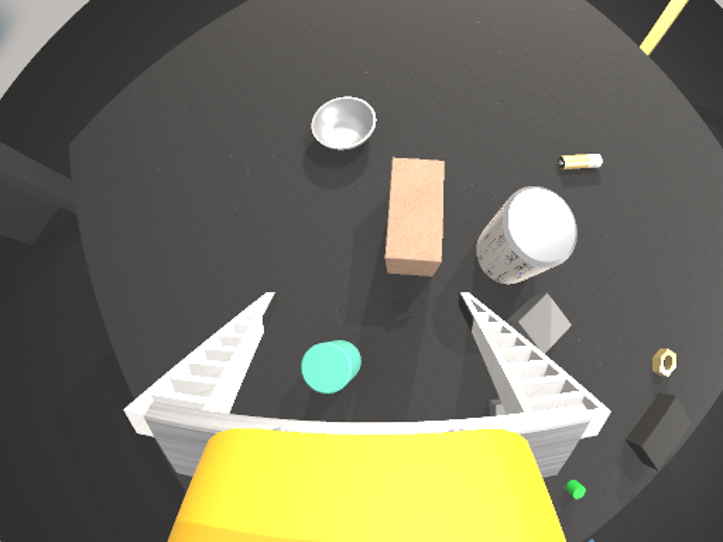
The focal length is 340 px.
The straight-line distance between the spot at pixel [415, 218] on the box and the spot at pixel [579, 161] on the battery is 25.6 centimetres.
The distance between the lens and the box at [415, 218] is 29.7 centimetres.
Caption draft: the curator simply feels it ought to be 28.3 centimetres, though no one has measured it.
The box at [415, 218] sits 29.7 centimetres from the camera.
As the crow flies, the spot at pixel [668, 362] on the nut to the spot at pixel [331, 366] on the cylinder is 43.7 centimetres.
